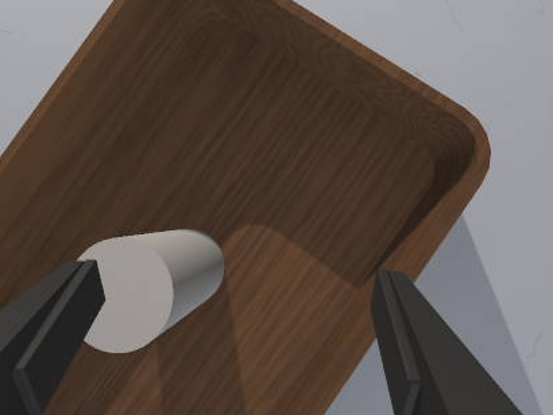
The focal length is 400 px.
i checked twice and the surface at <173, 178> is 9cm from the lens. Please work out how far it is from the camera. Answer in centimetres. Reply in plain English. The scene depth at the surface at <173, 178> is 9cm.
